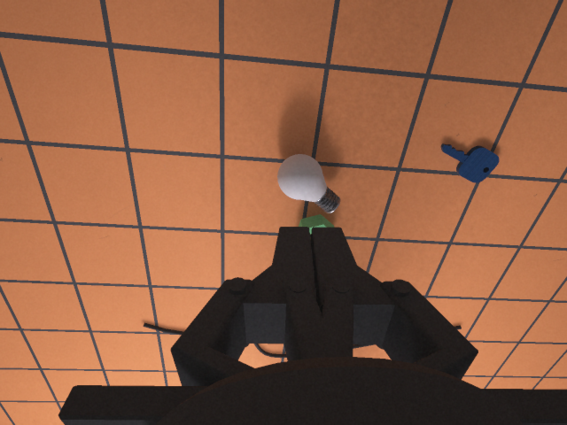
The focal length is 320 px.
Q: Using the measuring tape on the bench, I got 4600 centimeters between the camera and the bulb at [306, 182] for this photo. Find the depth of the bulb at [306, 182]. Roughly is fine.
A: I think there's been a mix-up: it looks like 19 centimeters, not 4600 centimeters.
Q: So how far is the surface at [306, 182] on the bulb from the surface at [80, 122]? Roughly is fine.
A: 14 centimeters
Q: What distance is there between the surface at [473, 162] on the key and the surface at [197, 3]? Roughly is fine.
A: 19 centimeters
